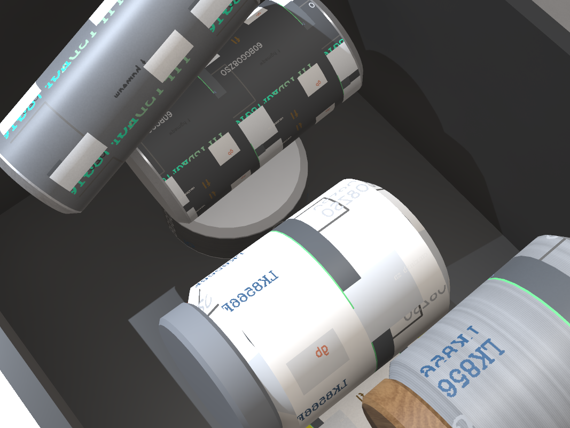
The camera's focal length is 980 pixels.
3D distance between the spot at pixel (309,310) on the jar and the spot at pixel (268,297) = 1.7 centimetres
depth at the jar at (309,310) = 38.6 centimetres
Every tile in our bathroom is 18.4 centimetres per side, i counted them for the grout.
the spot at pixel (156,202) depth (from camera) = 56.6 centimetres
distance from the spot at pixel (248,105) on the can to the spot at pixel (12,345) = 17.7 centimetres
